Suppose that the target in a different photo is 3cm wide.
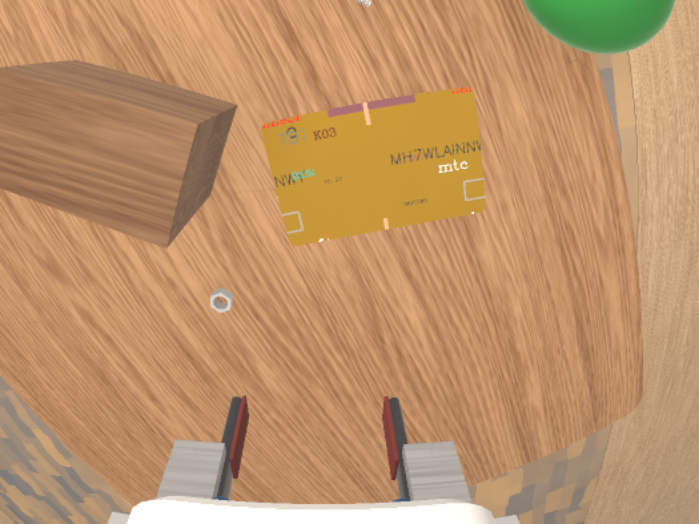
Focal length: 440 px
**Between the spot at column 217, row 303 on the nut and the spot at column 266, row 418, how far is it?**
approximately 7.9cm

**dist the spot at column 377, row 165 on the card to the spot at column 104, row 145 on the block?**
approximately 10.3cm

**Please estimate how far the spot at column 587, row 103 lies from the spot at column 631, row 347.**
approximately 15.1cm

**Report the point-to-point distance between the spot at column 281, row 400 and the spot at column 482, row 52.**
approximately 19.5cm

